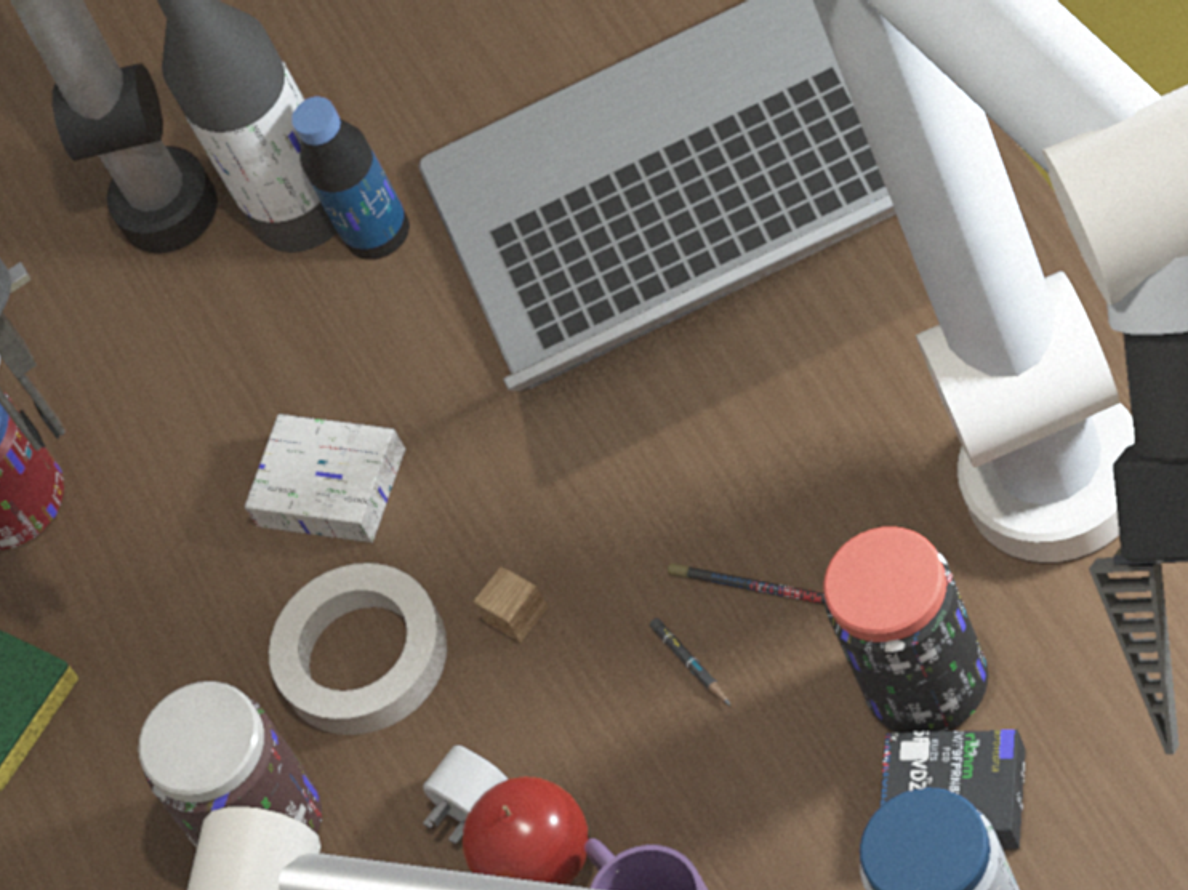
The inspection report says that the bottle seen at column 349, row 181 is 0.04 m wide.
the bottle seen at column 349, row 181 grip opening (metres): 0.04
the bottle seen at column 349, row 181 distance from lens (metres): 2.65
